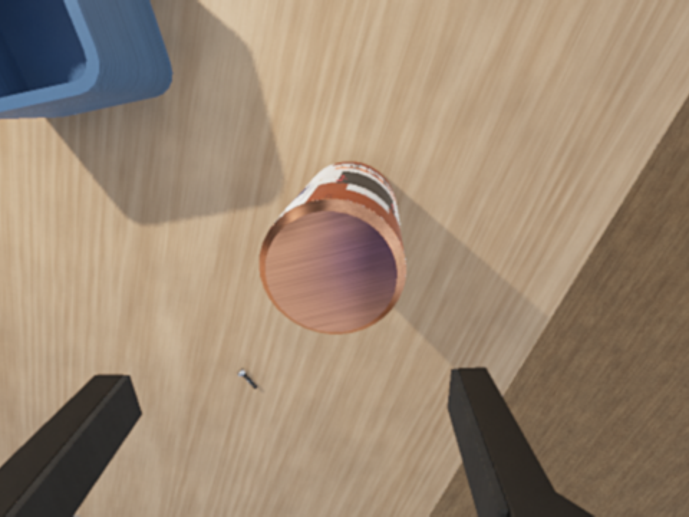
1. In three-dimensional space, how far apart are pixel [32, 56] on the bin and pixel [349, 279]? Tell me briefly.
Close to 0.264m.
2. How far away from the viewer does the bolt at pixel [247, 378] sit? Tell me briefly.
About 0.341m.
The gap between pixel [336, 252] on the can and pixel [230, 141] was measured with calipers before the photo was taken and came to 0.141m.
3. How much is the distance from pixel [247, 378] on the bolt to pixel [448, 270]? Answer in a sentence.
I get 0.183m.
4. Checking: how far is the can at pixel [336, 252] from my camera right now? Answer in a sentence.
That's 0.148m.
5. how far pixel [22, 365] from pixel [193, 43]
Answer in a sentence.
I get 0.301m.
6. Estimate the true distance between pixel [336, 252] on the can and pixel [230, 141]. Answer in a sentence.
It's 0.141m.
